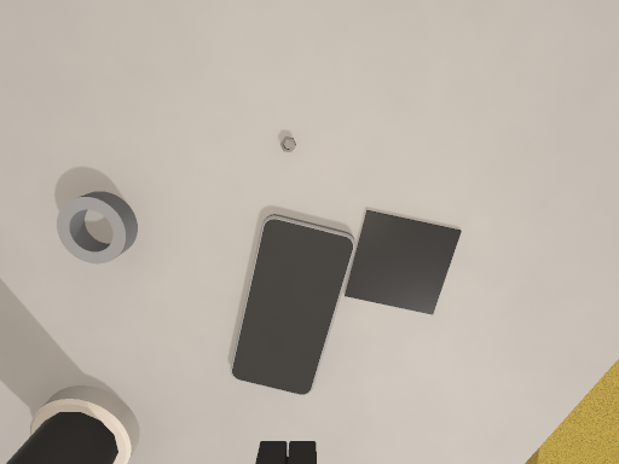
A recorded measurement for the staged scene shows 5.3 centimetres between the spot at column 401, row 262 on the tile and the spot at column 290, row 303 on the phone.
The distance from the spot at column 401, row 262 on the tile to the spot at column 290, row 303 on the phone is 5.3 centimetres.
